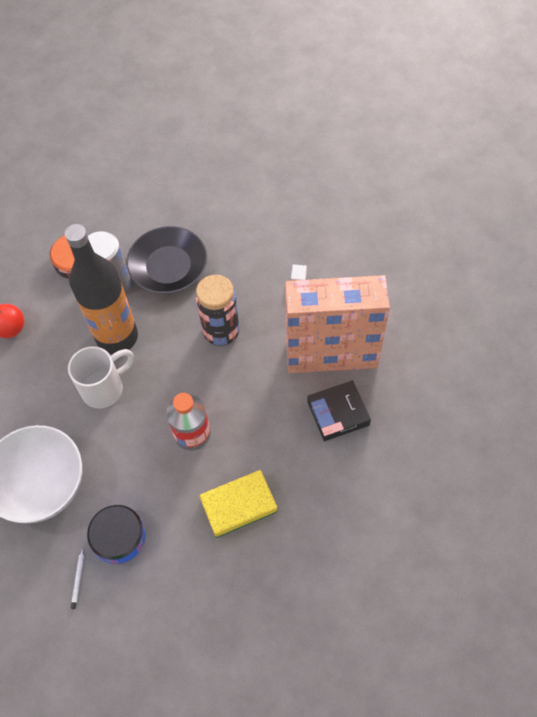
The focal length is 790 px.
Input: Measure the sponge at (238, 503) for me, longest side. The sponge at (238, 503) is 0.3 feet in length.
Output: 0.3 feet
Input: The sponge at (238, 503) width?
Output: 0.2 feet
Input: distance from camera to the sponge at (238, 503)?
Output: 3.6 feet
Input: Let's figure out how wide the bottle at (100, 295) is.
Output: 0.2 feet
